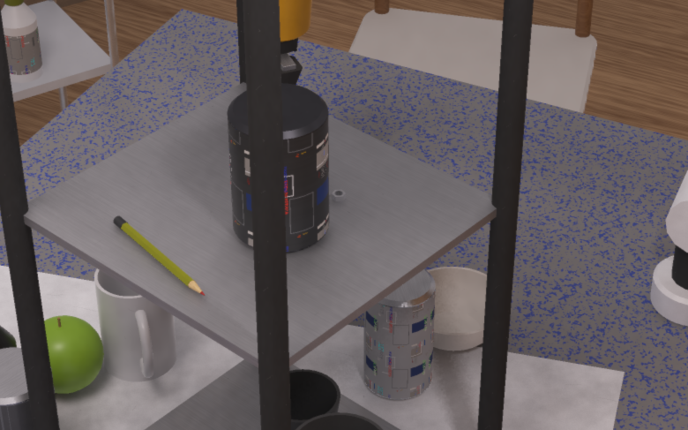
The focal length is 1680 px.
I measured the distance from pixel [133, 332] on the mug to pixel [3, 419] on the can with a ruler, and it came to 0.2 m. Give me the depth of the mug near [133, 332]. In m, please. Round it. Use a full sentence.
Seen from the camera, the mug near [133, 332] lies at a depth of 1.8 m.
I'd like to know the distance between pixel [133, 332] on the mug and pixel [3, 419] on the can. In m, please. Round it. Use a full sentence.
The distance from pixel [133, 332] on the mug to pixel [3, 419] on the can is 0.2 m.
